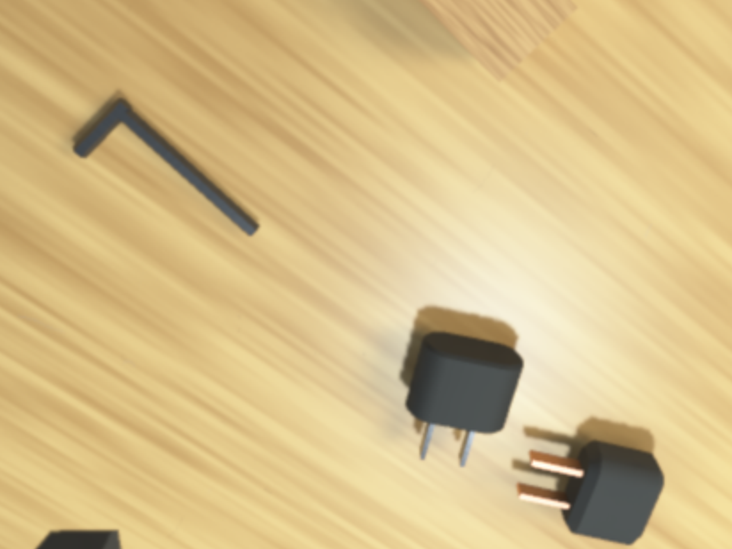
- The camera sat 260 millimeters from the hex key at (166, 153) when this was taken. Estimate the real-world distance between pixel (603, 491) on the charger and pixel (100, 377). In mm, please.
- I get 161 millimeters.
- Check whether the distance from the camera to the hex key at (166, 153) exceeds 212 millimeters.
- Yes
